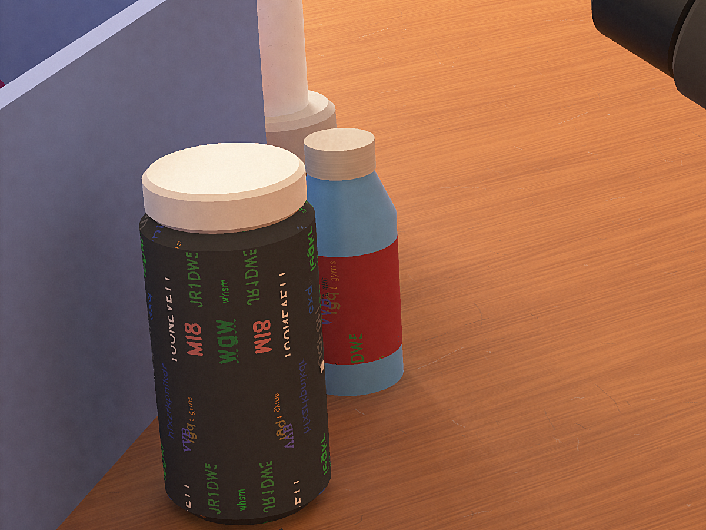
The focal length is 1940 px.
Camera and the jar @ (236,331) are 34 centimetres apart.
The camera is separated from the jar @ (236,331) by 34 centimetres.
